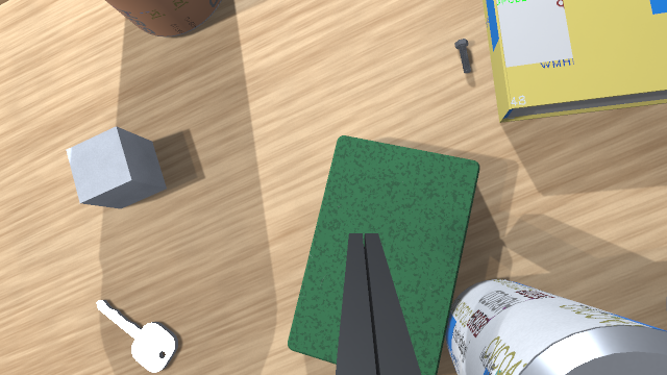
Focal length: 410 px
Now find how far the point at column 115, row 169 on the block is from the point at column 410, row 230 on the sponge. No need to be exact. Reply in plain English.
16 cm or so.
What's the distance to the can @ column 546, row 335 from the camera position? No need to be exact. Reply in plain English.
Depth: 9 cm.
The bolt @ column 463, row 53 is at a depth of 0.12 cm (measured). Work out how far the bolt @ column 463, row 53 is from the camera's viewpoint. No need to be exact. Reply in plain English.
0.12 cm can't be right. It looks like about 22 cm.
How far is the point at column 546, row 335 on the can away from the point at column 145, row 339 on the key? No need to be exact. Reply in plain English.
Around 22 cm, point to point.
